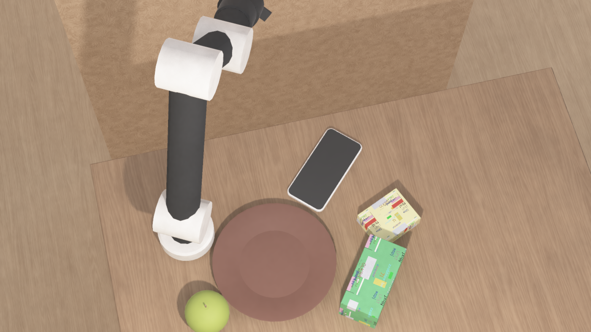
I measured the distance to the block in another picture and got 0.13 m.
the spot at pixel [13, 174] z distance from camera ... 2.8 m
